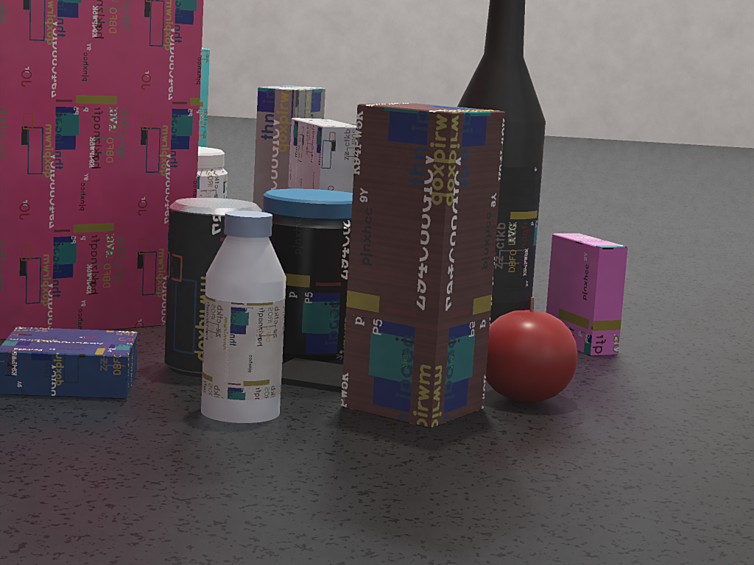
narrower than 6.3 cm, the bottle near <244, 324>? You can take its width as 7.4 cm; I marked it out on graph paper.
Nope.
